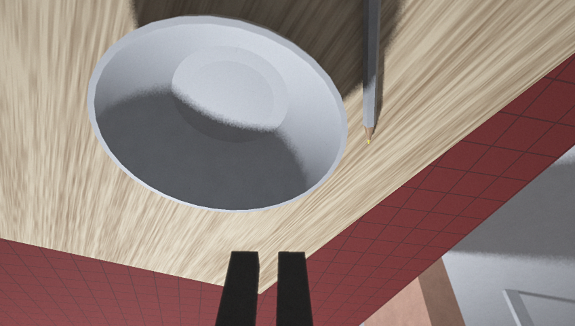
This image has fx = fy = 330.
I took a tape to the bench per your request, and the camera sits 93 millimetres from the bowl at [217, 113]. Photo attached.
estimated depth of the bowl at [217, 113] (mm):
93
